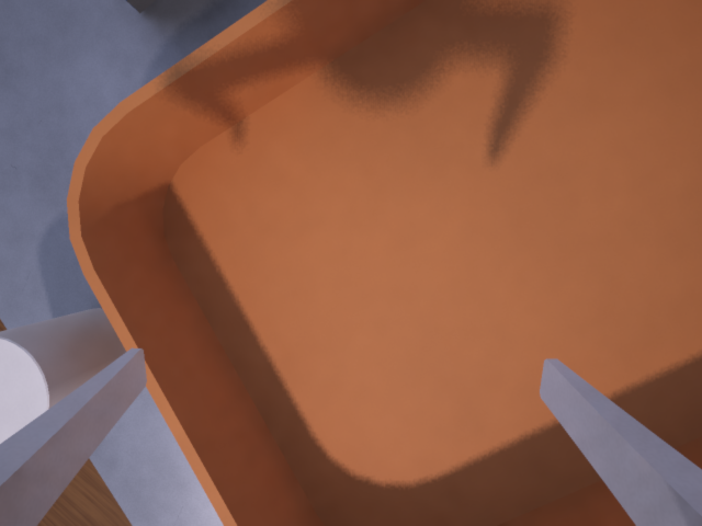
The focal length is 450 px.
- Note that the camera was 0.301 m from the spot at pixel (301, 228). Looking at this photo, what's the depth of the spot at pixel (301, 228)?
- 0.301 m
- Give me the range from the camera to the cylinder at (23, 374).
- 0.226 m
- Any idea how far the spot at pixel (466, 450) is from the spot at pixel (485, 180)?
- 0.179 m
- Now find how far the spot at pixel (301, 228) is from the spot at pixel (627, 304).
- 0.212 m
